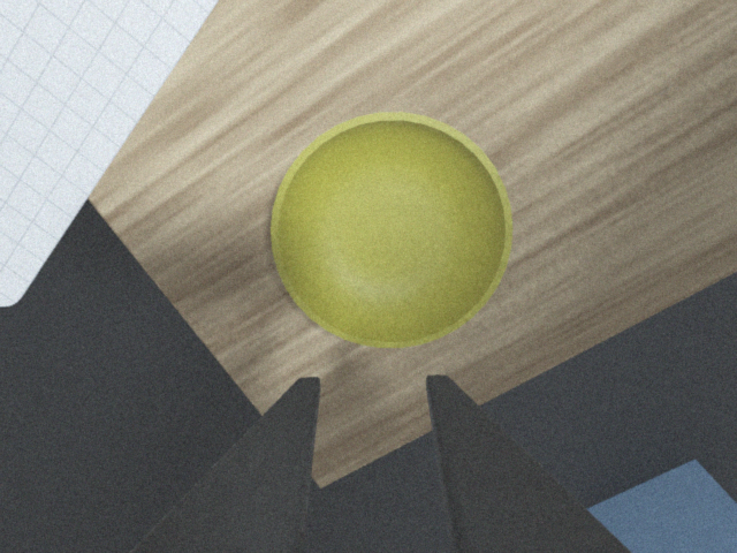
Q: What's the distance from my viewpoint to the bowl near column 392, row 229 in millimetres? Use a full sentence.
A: The bowl near column 392, row 229 sits 223 mm from the camera.
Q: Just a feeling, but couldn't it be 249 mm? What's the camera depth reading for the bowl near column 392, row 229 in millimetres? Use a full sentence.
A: The range from the camera to the bowl near column 392, row 229 is 223 mm.
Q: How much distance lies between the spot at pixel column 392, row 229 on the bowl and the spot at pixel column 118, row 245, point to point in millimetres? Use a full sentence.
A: A string stretched from the spot at pixel column 392, row 229 on the bowl to the spot at pixel column 118, row 245 would measure 1113 mm.
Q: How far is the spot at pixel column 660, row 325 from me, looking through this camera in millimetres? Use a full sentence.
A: The spot at pixel column 660, row 325 has a depth from the camera of 1199 mm.
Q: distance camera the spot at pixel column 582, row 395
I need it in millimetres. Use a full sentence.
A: The spot at pixel column 582, row 395 is at a depth of 1262 mm.
